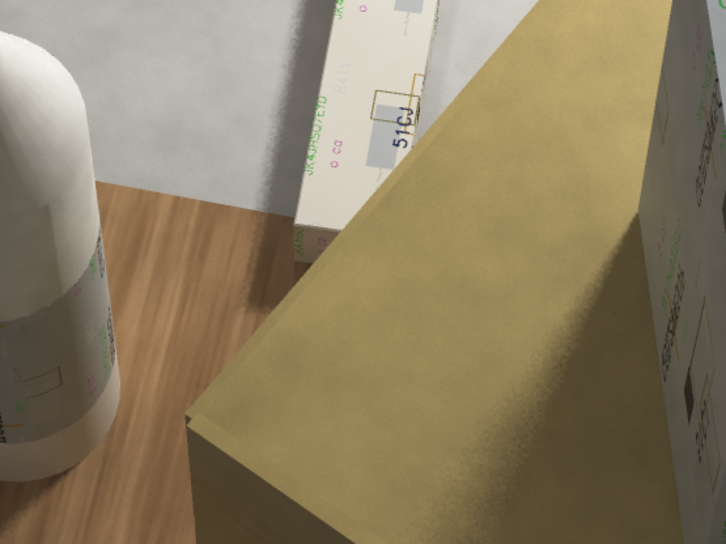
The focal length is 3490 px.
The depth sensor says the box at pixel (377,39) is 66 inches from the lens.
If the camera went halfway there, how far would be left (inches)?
33
